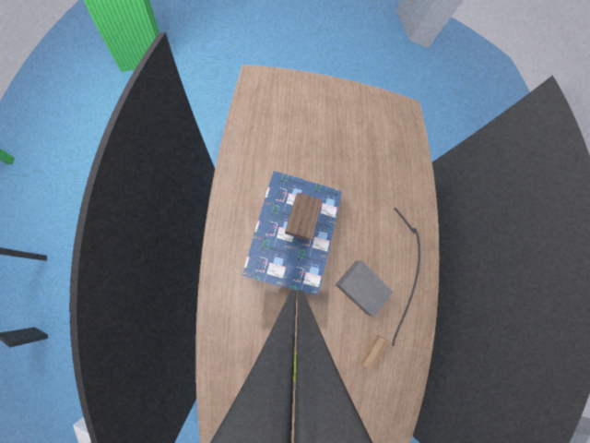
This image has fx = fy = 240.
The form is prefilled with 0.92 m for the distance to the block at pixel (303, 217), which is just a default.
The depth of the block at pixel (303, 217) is 0.407 m.
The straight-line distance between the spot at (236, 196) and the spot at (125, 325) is 0.404 m.
